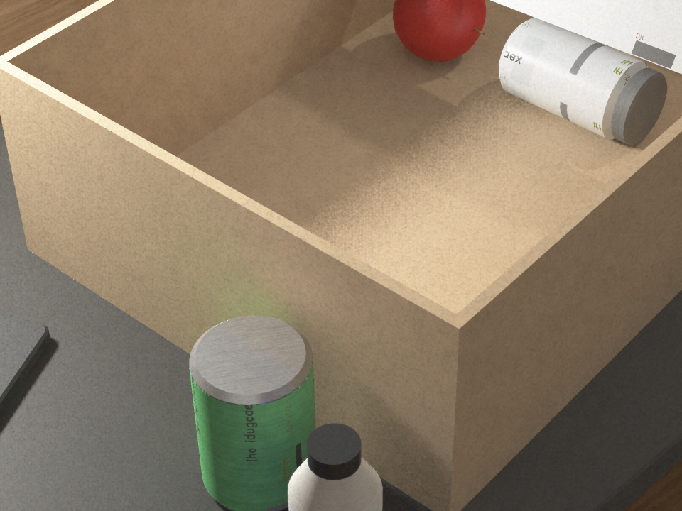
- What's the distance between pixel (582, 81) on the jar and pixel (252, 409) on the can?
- The Euclidean distance from pixel (582, 81) on the jar to pixel (252, 409) on the can measures 45.6 cm.
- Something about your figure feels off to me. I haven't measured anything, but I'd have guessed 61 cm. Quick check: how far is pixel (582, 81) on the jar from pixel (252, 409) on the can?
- In the real scene, pixel (582, 81) on the jar and pixel (252, 409) on the can are separated by 45.6 cm, point to point.
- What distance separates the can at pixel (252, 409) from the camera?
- Seen from the camera, the can at pixel (252, 409) lies at a depth of 89.8 cm.
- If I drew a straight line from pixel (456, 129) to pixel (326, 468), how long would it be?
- The vector from pixel (456, 129) to pixel (326, 468) has a length of 48.6 cm.
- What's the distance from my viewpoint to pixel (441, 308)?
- The scene depth at pixel (441, 308) is 86 cm.
